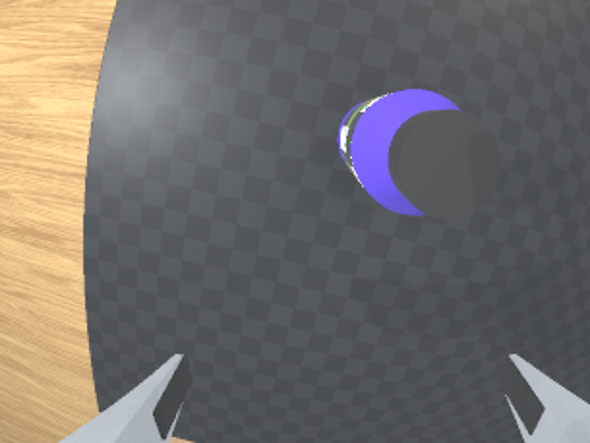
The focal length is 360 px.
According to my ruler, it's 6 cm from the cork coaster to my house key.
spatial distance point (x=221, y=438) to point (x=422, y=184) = 27 cm
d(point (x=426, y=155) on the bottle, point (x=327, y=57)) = 11 cm
